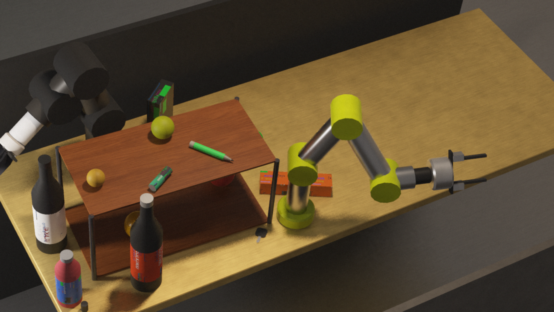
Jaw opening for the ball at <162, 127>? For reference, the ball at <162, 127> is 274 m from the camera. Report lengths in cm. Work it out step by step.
274 m can't be right, so I'll go by the picture.
Depth ≈ 274.0 cm
Edge pixels: (151, 127), (174, 127)
Apparent size = 174 - 151 = 23 px
Focal length ≈ 1140 px
Real size = depth * apparent size / focal length = 274.0 * 23 / 1140 = 5.5 cm
